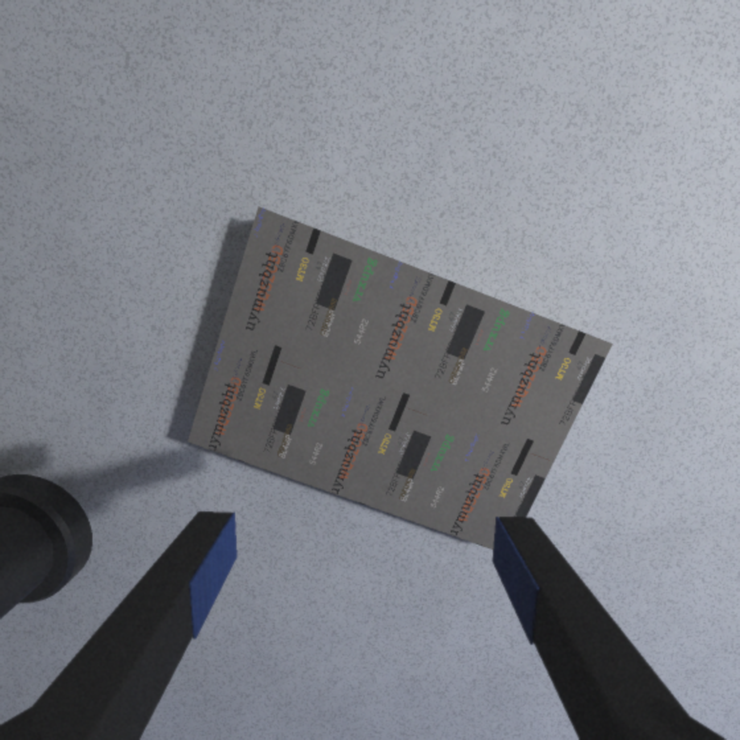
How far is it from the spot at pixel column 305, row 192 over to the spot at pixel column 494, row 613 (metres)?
0.321 m
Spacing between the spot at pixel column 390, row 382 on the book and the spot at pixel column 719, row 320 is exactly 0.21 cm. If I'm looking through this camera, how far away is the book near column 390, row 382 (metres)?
0.242 m
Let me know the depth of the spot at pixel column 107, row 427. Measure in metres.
0.278 m
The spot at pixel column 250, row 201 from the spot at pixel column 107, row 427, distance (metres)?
0.18 m
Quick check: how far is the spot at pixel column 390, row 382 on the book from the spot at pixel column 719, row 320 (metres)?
0.21 cm can't be right. It looks like about 0.212 m.
